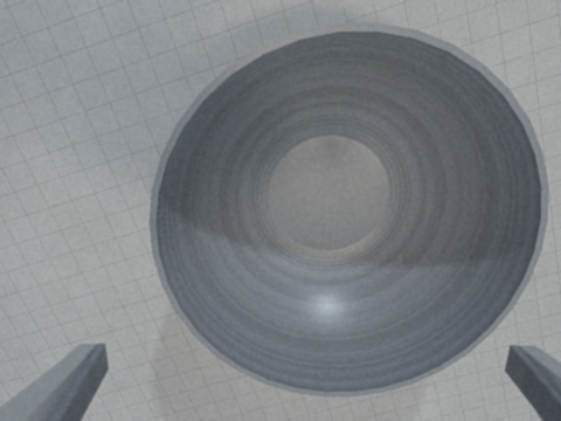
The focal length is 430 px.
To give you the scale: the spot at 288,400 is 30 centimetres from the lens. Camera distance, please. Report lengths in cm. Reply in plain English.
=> That's given as 30cm.
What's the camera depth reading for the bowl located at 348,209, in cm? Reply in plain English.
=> 25.2cm from the camera.
